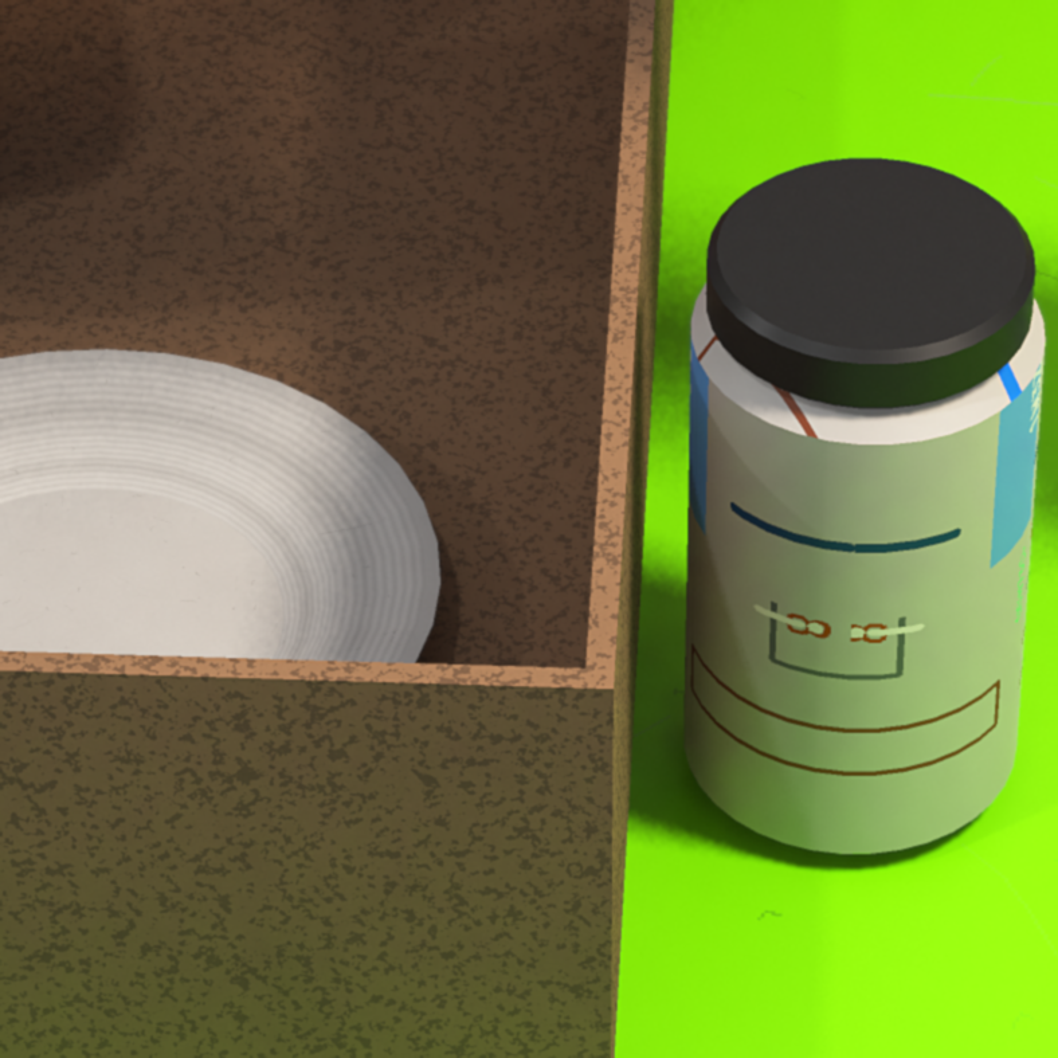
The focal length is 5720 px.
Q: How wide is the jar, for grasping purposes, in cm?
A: 7cm.
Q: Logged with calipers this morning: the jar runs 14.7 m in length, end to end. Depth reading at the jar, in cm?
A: 112.9cm.
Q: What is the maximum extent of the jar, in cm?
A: About 14.7cm, going by the photo. Is 14.7 m a typo?
